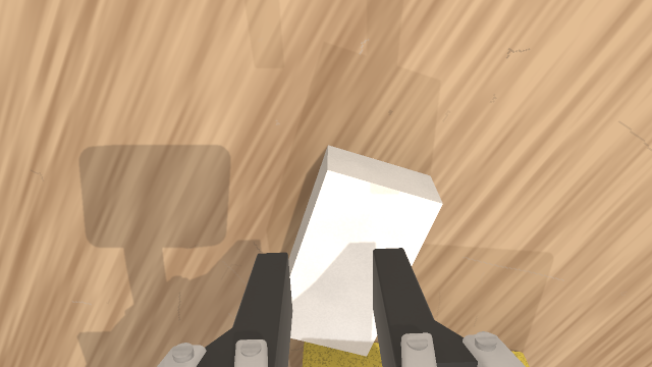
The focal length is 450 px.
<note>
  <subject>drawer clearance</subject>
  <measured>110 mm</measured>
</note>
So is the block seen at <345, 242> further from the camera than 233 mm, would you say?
No.
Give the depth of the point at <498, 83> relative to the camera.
The z-distance from the camera to the point at <498, 83> is 157 mm.
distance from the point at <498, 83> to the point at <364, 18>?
A straight line from the point at <498, 83> to the point at <364, 18> would be 52 mm long.
